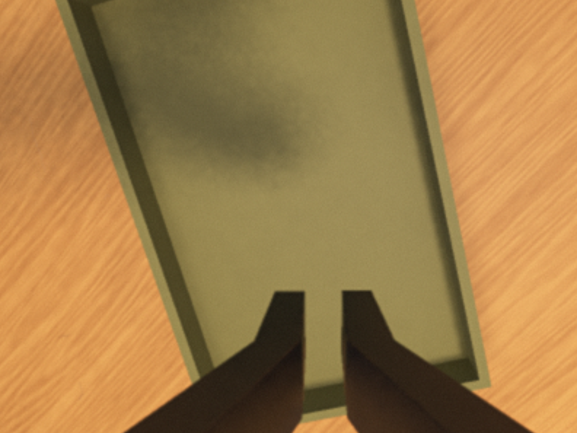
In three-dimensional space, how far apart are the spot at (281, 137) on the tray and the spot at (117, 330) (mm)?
178 mm
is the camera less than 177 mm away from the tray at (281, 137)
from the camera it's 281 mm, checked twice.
nope
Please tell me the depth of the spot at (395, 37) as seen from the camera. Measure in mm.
259 mm
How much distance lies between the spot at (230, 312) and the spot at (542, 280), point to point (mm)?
206 mm
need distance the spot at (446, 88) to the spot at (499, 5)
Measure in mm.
53 mm
